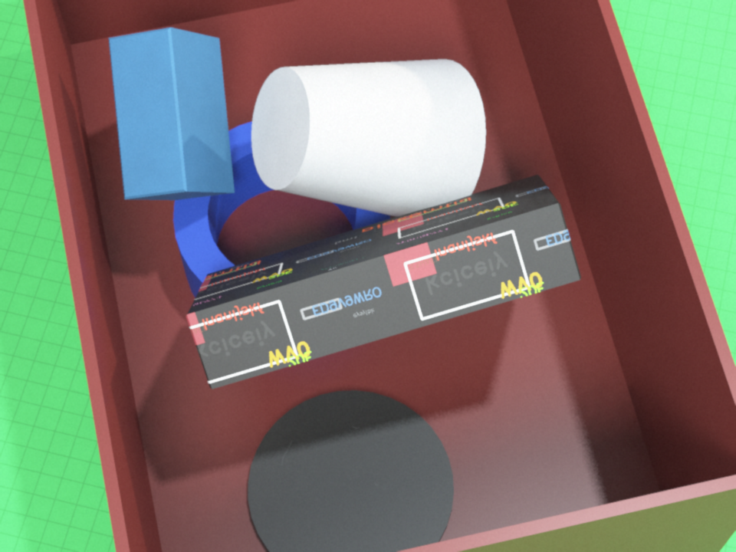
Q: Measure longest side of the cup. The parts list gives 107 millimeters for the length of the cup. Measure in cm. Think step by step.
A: True size = 10.7 cm, as given
So the length is 10.7 cm.
